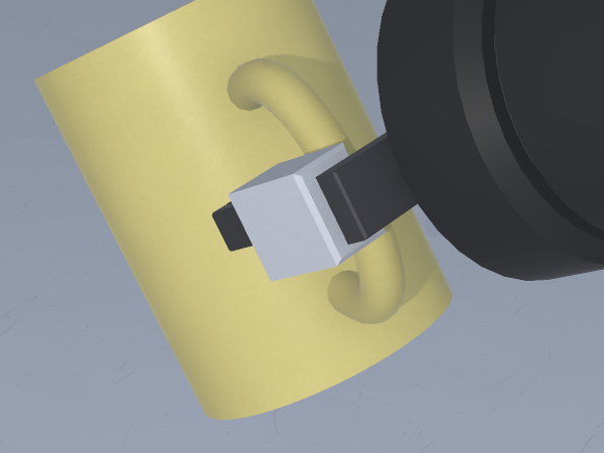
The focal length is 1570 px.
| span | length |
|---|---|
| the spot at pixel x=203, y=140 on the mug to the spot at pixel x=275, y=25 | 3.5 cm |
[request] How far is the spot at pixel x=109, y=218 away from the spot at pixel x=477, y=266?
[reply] Around 68.6 cm
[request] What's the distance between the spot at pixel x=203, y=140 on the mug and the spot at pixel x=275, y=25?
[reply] 3.5 cm
